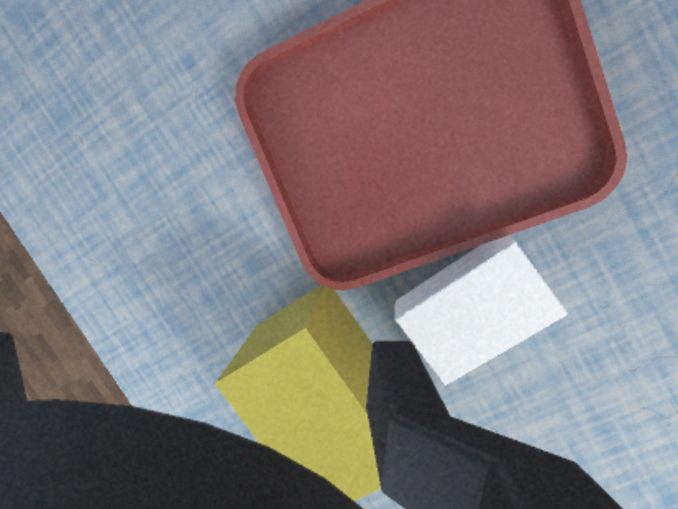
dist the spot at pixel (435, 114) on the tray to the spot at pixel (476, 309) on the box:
12.2 cm
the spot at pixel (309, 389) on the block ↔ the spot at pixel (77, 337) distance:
112.8 cm
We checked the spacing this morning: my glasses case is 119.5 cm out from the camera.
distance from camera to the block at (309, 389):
28.1 cm
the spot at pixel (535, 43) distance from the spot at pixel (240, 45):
18 cm
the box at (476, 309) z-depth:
31.3 cm
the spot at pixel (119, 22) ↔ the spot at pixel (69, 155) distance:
10 cm
